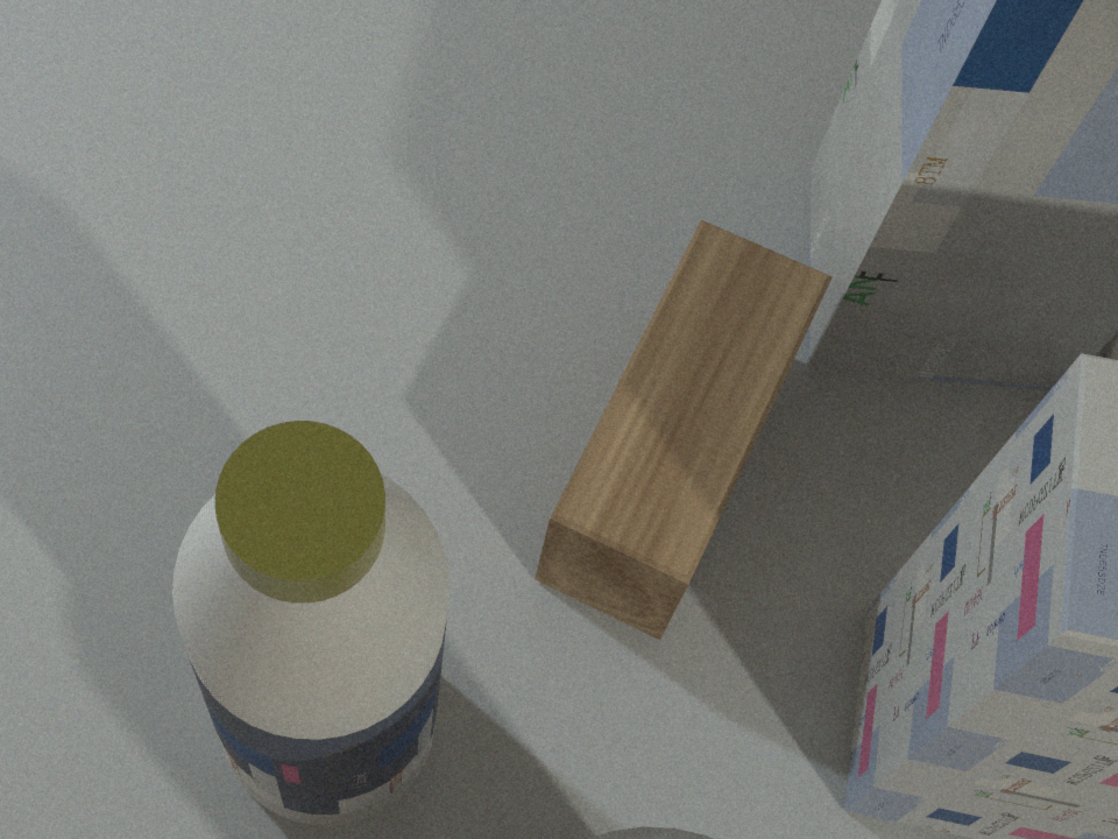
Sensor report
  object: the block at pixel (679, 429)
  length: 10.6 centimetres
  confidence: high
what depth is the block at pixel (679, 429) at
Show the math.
Actual size ≈ 10.6 cm (given)
Edge pixels: (592, 606), (765, 247)
Size in the image = √((765 − 592)² + (606 − 247)²) = 399 px
Focal length ≈ 1810 px
Depth = focal length × actual size ÷ size in the image = 1810 × 10.6 ÷ 399 = 48.1 cm
